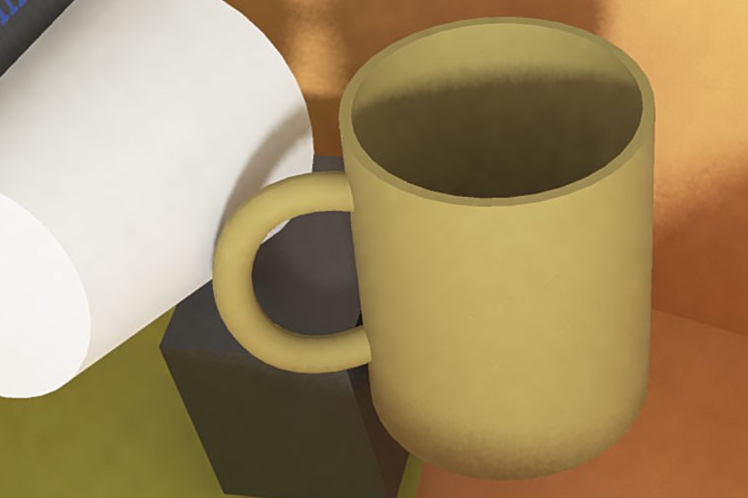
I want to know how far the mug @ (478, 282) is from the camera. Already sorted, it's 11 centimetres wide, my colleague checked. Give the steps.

Actual span: about 11.0 cm (as stated)
Edge pixels: (217, 241), (651, 252)
Span in pixels = sqrt((651 - 217)^2 + (252 - 241)^2) = 434 px
Focal length: about 1770 px
Distance from the camera = focal length * actual span / span in pixels = 1770 * 11.0 / 434 = 44.9 cm
